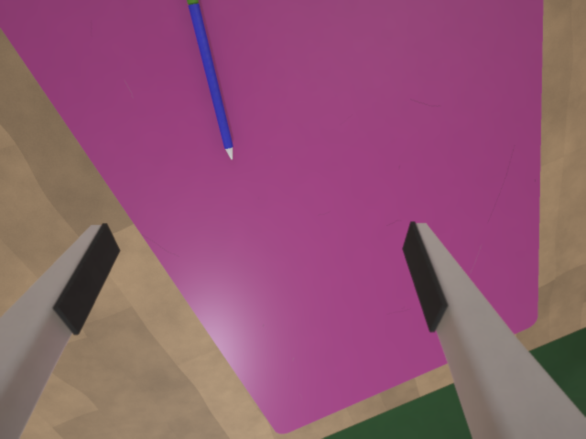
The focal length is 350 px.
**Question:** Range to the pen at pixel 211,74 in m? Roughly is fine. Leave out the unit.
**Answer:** 0.25

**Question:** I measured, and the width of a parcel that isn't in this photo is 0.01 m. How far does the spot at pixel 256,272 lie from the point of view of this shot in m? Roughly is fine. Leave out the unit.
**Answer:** 0.34

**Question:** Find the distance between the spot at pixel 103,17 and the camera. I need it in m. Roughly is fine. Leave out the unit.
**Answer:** 0.23

